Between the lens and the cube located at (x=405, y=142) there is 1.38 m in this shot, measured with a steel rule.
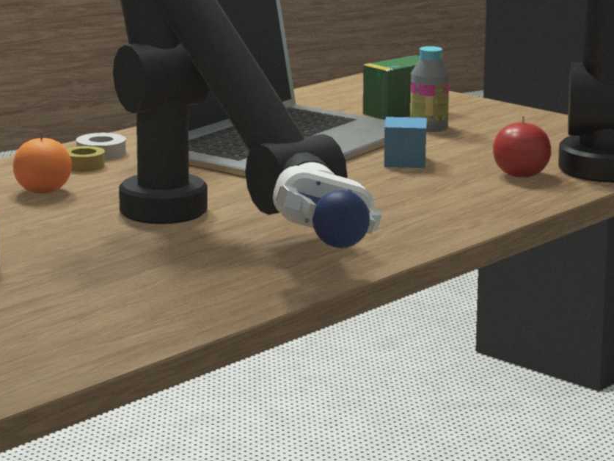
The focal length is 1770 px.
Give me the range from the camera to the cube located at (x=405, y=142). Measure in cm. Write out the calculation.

Distance from the camera: about 138.0 cm (as stated)
So the depth is 138.0 cm.
